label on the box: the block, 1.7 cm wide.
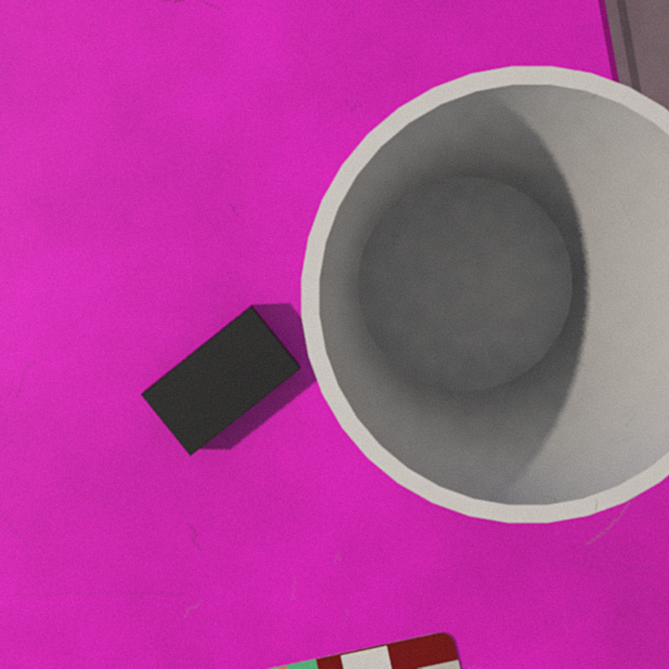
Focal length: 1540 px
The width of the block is 1.7 cm.
